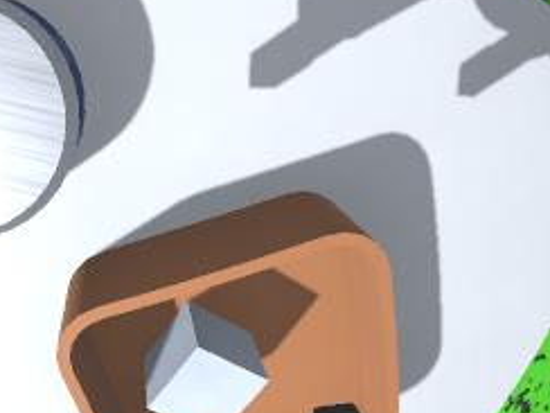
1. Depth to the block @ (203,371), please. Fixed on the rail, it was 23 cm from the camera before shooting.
The distance from the camera to the block @ (203,371) is 23 cm.
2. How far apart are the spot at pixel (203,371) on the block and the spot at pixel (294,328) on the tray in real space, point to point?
The vector from the spot at pixel (203,371) on the block to the spot at pixel (294,328) on the tray has a length of 7 cm.
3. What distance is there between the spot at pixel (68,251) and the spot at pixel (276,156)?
The direct distance between the spot at pixel (68,251) and the spot at pixel (276,156) works out to 11 cm.
